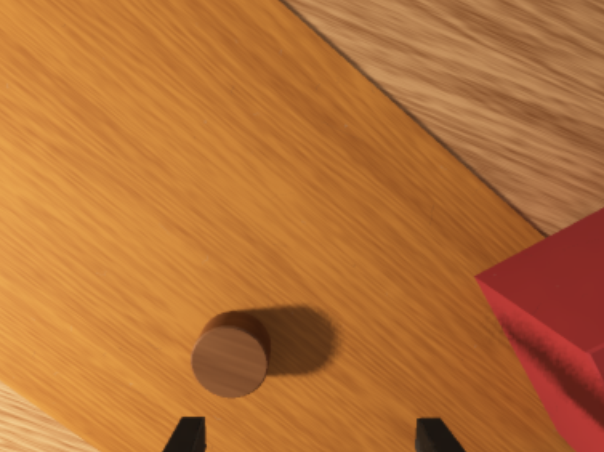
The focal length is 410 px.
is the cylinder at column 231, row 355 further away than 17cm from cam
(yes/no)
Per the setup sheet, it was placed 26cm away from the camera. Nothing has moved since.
Yes.
